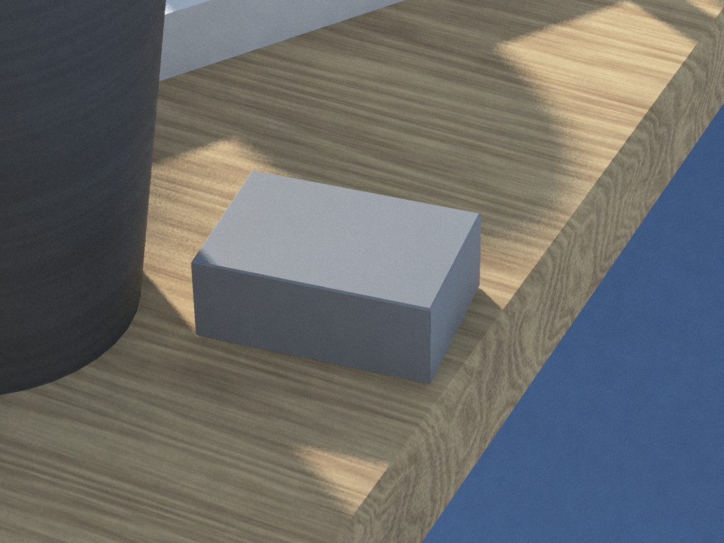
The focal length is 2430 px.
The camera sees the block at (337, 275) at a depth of 478 mm.
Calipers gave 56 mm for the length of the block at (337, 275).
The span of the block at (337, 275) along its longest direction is 56 mm.
